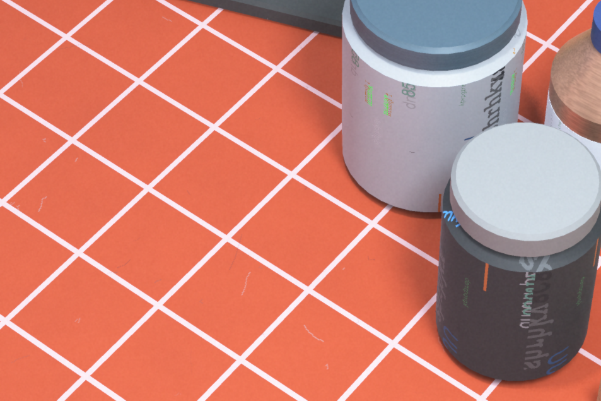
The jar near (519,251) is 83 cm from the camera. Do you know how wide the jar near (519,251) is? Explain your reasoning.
Depth = 83.0 cm (from the question)
Edges: (440, 240), (598, 262)
Size in pixels = √((598 - 440)² + (262 - 240)²) = 160 px
Focal length ≈ 2080 px
Physical size = depth · size in pixels / focal length = 83.0 · 160 / 2080 = 6.4 cm
